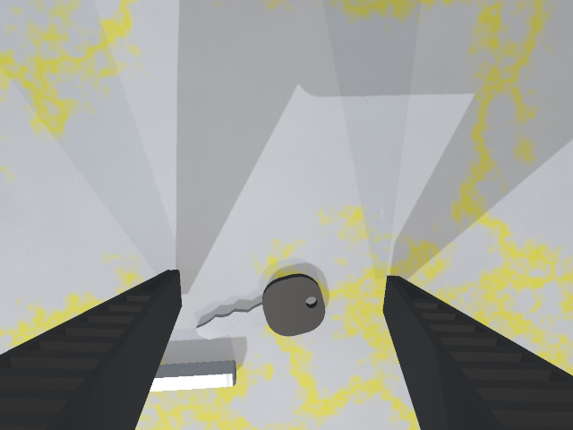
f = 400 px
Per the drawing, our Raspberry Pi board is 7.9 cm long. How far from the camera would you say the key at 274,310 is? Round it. 13 cm, roughly.
